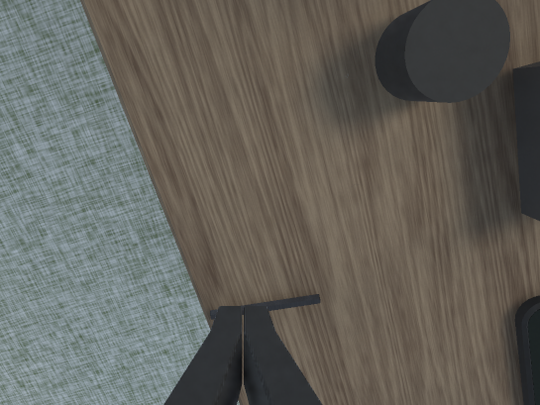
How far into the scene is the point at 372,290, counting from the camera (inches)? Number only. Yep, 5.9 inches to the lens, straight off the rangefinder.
5.9
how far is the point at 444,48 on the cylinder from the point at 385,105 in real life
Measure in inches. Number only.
1.1
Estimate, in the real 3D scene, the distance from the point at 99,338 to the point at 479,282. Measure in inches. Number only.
38.6
